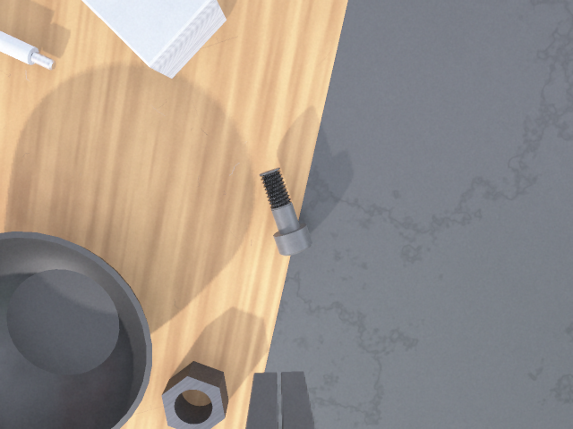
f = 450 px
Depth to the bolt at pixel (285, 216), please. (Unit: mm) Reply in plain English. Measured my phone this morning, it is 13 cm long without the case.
The distance between the lens and the bolt at pixel (285, 216) is 228 millimetres.
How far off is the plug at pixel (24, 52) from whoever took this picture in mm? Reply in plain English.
Measured from the camera, the plug at pixel (24, 52) is 220 millimetres away.
